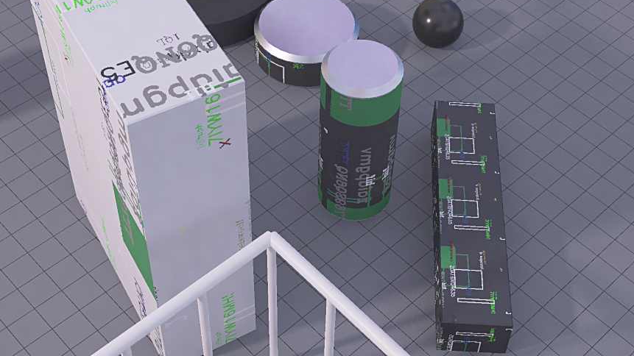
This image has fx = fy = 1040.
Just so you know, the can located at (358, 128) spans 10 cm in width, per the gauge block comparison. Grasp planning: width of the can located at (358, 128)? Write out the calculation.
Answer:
Real span = 10.0 cm (your figure)
No estimate is needed, so the answer is 10.0 cm.
